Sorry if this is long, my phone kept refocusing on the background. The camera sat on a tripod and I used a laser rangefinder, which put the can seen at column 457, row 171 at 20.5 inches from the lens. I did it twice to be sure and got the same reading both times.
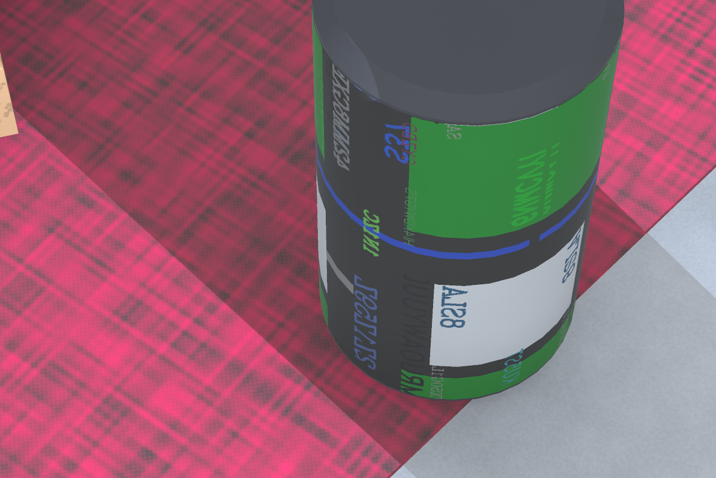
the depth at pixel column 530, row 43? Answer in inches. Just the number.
20.1

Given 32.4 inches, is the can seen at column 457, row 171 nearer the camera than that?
yes

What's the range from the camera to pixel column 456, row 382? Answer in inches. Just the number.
24.1

